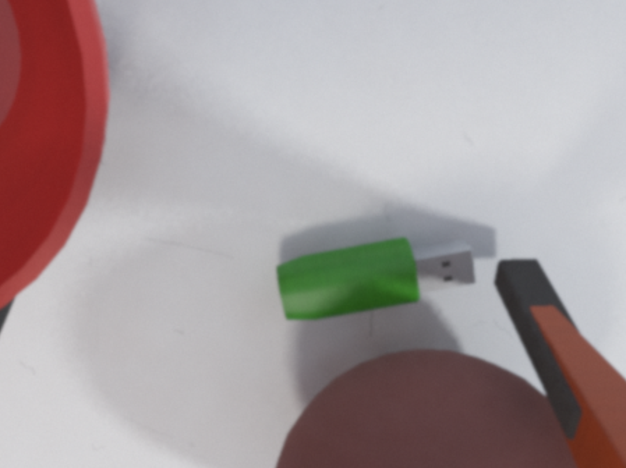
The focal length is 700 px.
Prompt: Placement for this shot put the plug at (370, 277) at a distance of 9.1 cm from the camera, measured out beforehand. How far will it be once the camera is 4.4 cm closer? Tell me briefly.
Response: Going by the figure you gave, it's 4.7 cm.

